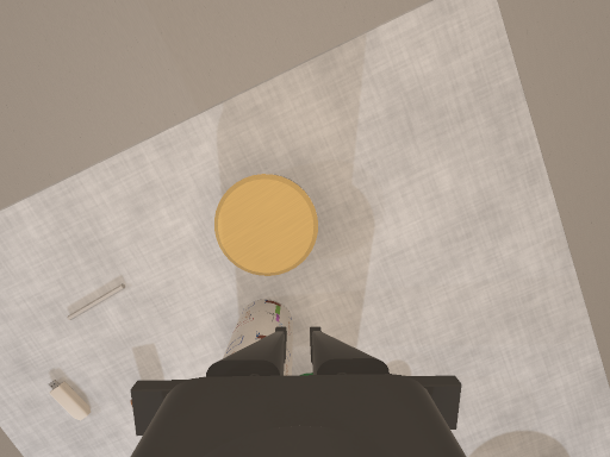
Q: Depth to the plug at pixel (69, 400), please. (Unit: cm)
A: Around 28.5 centimeters.
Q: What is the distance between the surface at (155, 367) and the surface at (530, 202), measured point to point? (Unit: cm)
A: Around 39.8 centimeters.
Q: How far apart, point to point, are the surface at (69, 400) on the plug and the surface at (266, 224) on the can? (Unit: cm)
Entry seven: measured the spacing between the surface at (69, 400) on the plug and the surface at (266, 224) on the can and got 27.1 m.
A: 27.1 m can't be right. It looks like about 27.1 centimeters.
